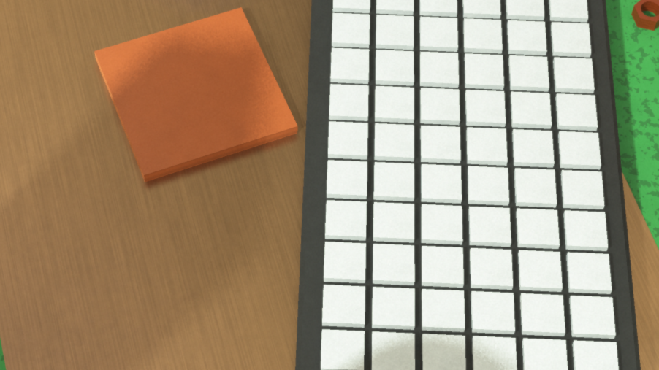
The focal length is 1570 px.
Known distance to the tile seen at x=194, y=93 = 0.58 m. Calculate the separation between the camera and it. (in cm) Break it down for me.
Depth: about 58.0 cm (as stated)
There's nothing to calculate: the depth is 58.0 cm.
